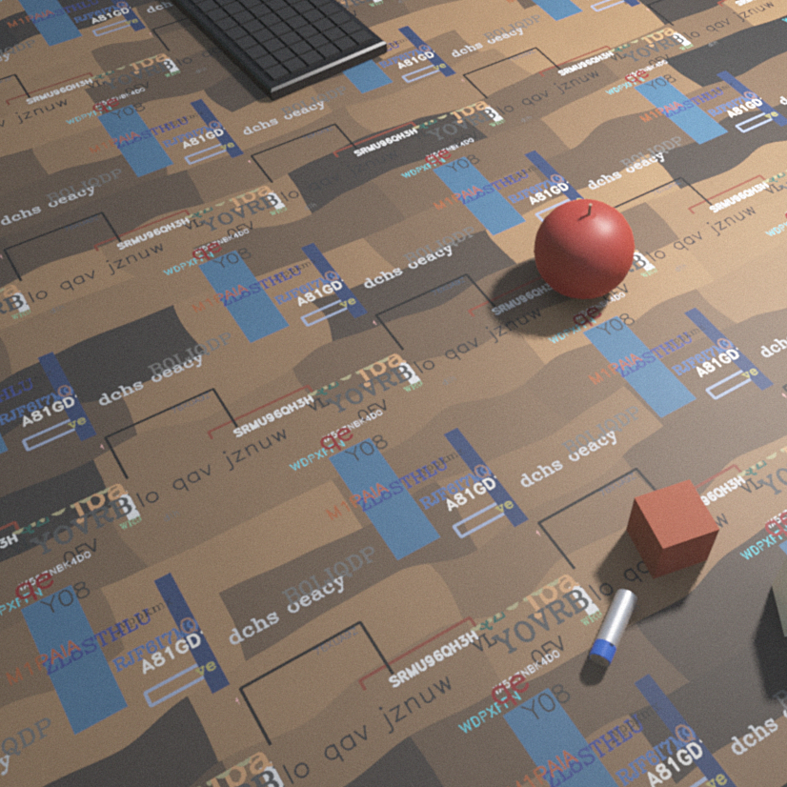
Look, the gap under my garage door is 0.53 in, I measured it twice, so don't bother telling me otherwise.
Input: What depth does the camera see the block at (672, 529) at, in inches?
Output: 27 in.
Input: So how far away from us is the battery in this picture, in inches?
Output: 26.5 in.
